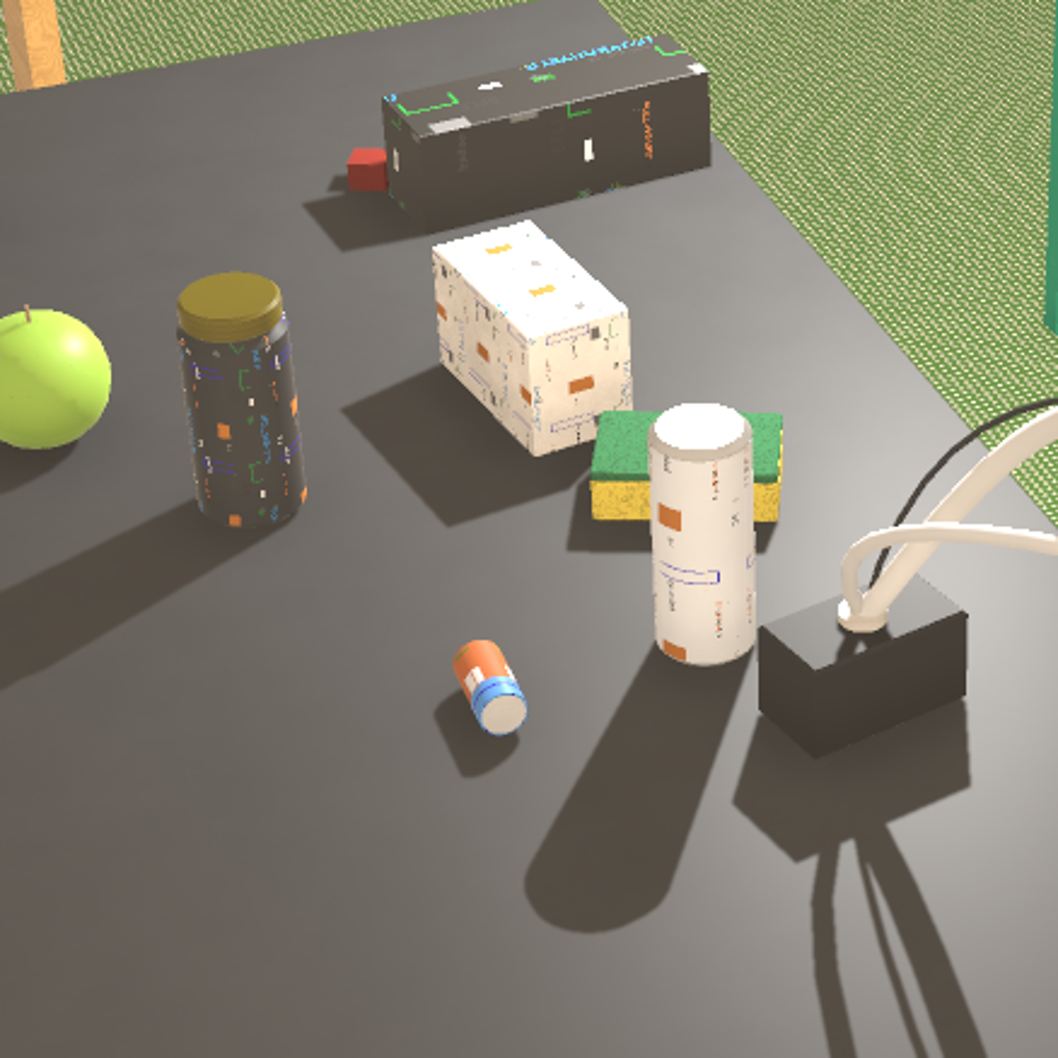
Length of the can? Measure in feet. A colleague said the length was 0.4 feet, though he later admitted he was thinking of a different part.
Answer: 0.5 feet
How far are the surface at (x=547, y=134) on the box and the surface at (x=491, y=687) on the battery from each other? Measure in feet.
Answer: 1.9 feet
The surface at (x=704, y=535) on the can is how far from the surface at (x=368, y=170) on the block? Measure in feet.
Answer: 2 feet
